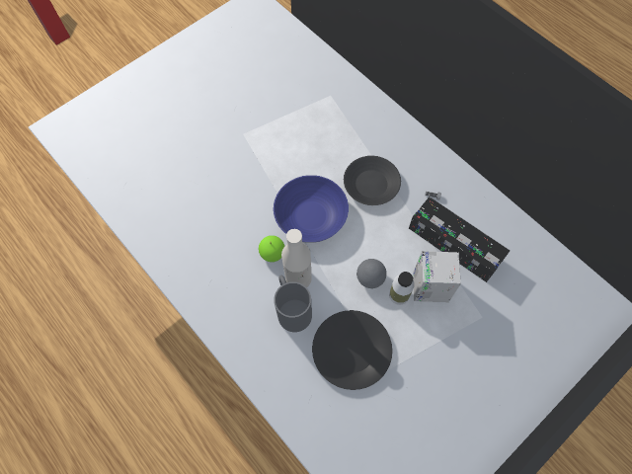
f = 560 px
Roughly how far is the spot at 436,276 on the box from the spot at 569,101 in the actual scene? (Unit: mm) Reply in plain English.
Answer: The vector from the spot at 436,276 on the box to the spot at 569,101 has a length of 480 millimetres.
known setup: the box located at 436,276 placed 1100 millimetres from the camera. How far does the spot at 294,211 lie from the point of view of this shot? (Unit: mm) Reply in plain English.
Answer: In camera coordinates, the spot at 294,211 has a depth of 1292 millimetres.
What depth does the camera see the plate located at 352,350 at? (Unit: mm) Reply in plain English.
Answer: The plate located at 352,350 is at a depth of 1159 millimetres.
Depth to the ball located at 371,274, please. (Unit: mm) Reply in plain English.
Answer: The ball located at 371,274 sits 1166 millimetres from the camera.
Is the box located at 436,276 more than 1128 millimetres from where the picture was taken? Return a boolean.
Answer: False
